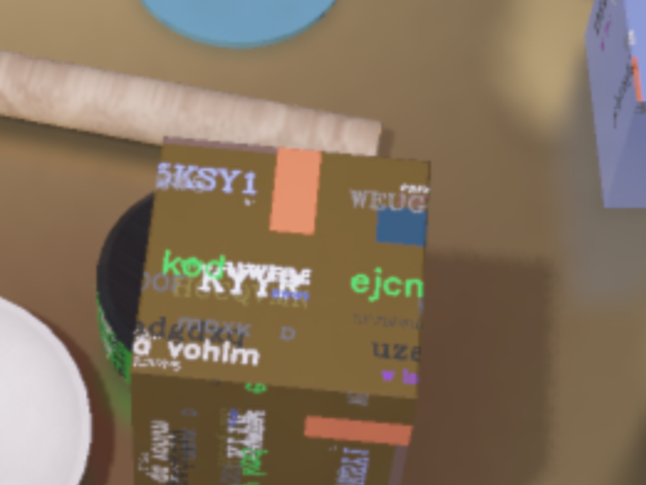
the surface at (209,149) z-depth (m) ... 0.584
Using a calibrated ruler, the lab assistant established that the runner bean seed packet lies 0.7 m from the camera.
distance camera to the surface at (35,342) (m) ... 0.758
